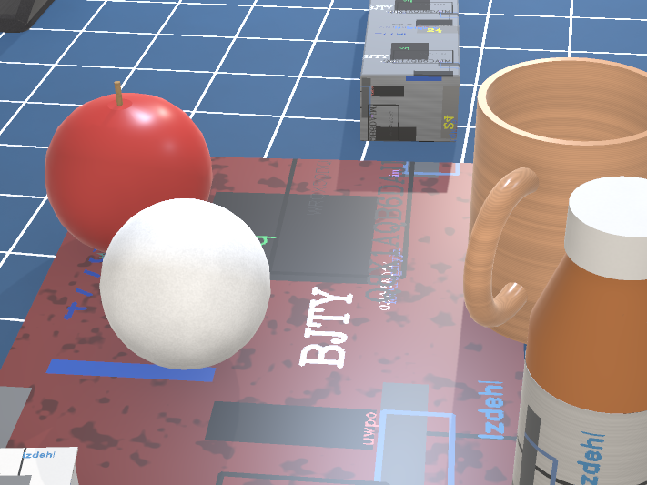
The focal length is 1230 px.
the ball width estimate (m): 0.062
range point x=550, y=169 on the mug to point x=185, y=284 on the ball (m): 0.134
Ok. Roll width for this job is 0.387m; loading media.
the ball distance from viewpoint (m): 0.433
